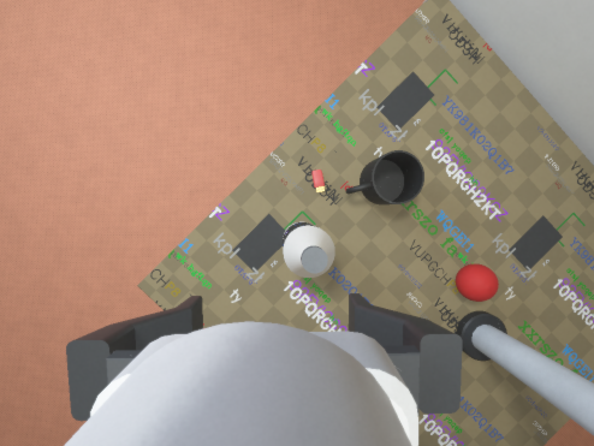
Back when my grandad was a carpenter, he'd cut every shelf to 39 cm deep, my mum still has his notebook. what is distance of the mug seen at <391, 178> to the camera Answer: approximately 55.5 cm
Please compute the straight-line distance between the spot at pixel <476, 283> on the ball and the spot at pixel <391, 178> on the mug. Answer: approximately 22.9 cm
